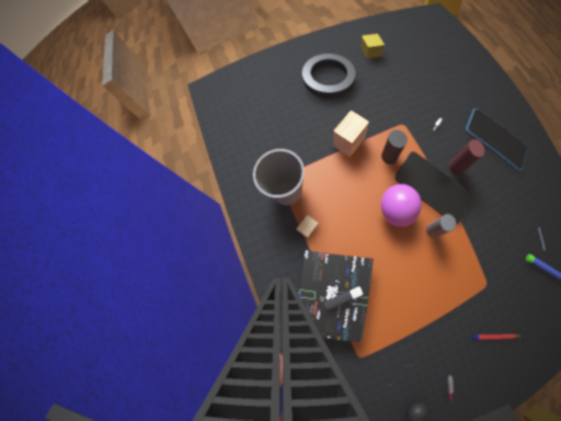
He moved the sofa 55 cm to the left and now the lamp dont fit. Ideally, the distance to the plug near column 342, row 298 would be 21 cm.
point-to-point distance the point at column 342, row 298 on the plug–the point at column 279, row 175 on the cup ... 23 cm.
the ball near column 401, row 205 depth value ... 38 cm.
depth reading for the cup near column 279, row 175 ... 47.5 cm.
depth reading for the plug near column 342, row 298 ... 37.1 cm.
